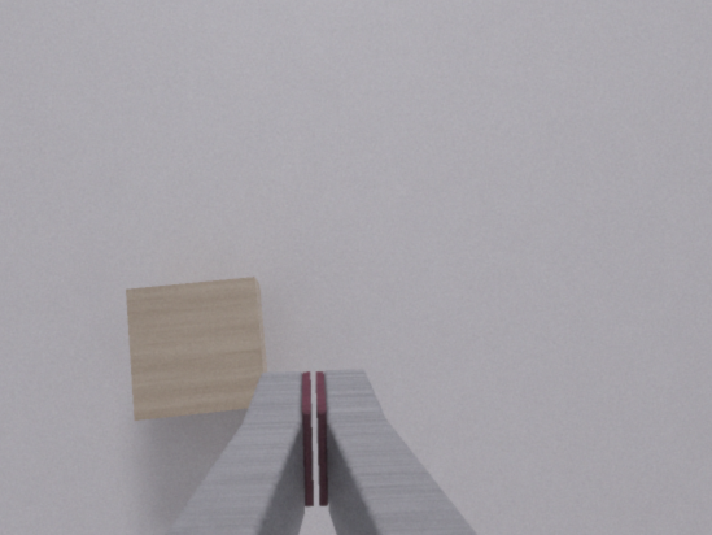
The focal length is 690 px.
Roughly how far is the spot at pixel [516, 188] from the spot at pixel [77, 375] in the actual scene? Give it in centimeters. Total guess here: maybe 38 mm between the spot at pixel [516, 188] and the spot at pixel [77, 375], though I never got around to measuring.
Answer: approximately 16.4 cm
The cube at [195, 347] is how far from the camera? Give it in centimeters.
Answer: approximately 19.7 cm
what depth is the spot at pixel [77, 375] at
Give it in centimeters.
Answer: approximately 22.8 cm
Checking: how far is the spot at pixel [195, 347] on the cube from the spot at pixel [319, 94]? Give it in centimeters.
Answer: approximately 10.2 cm
